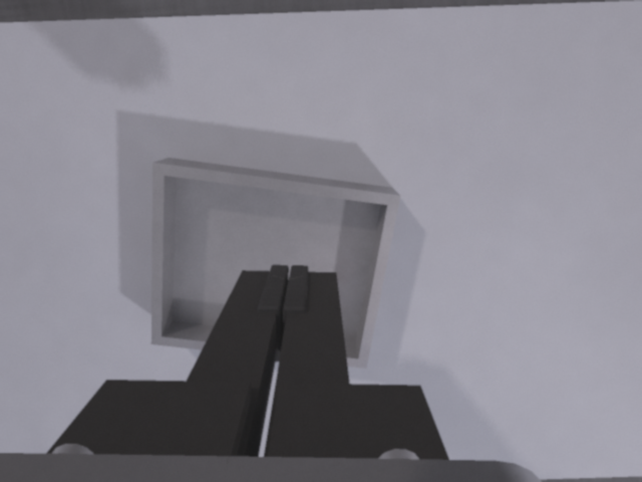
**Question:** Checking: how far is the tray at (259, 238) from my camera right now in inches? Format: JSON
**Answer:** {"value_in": 7.2}

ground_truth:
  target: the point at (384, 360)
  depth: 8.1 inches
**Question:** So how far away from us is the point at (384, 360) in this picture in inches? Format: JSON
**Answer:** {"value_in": 8.1}

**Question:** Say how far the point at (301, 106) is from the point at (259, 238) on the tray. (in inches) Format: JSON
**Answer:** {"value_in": 2.3}

